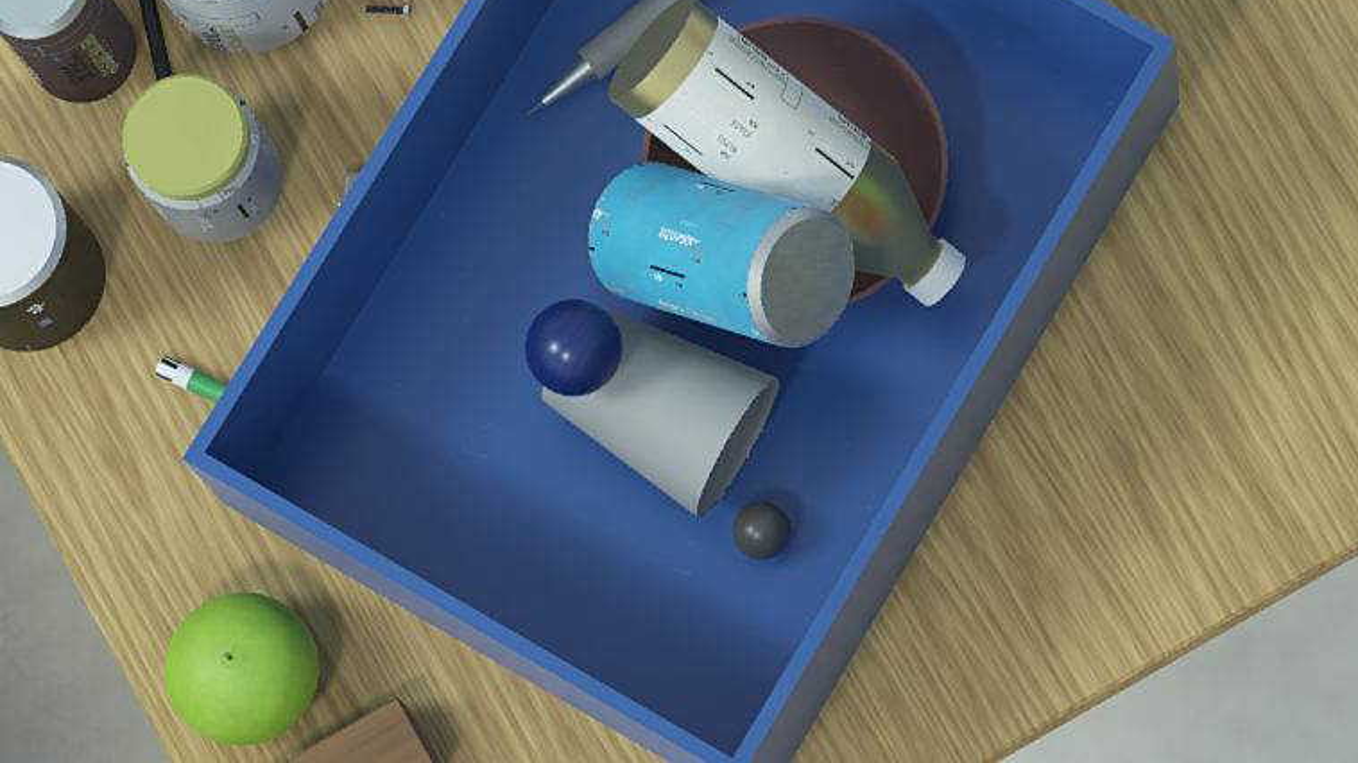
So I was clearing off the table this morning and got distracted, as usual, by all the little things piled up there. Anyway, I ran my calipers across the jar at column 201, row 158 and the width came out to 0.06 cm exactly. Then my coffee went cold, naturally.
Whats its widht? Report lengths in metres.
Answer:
I think there's been a mix-up: it looks like 0.06 metres, not 0.06 cm.
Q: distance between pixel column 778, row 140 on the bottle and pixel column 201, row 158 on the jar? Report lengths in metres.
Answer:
0.28 metres.
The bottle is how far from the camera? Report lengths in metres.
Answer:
2.83 metres.
